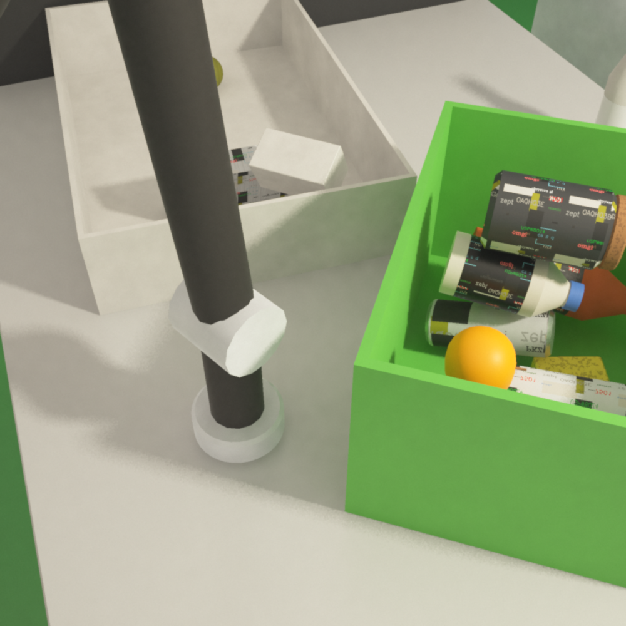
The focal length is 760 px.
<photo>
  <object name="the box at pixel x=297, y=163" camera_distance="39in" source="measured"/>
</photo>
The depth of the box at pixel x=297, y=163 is 39in.
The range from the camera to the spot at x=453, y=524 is 30in.
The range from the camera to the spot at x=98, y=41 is 55in.
